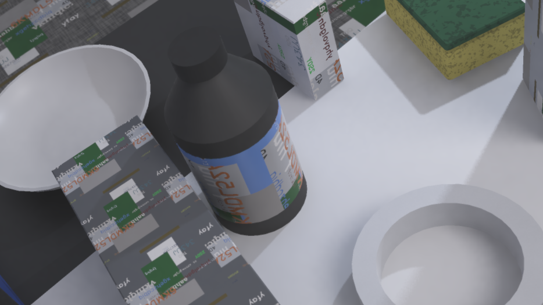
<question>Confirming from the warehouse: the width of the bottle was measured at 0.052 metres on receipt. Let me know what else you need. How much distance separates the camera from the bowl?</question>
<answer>0.513 metres</answer>
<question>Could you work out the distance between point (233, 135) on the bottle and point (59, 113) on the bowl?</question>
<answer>0.208 metres</answer>
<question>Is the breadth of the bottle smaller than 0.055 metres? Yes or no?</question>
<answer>Yes</answer>
